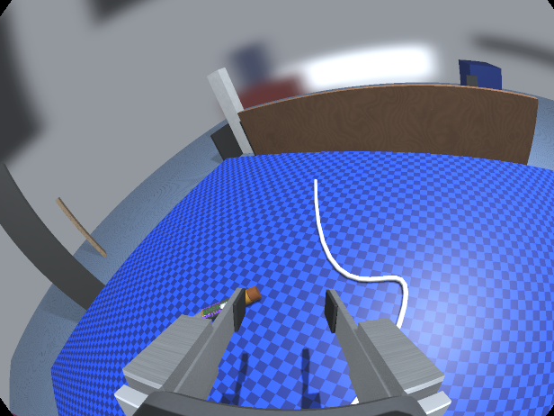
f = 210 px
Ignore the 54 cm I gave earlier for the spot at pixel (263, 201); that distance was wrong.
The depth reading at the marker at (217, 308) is 23.7 cm.
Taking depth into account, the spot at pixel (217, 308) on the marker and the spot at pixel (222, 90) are 227.2 cm apart.
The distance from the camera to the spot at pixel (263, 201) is 41.2 cm.
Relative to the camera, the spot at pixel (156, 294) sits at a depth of 31.2 cm.
